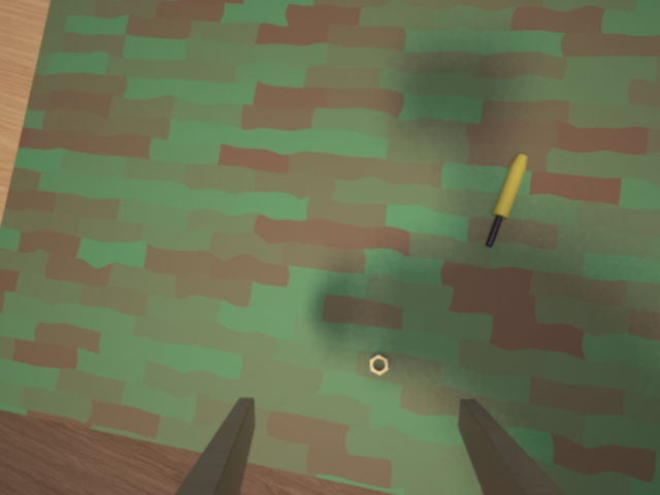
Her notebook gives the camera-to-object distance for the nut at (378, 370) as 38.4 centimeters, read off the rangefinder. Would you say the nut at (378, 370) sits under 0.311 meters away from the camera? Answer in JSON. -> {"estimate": false}
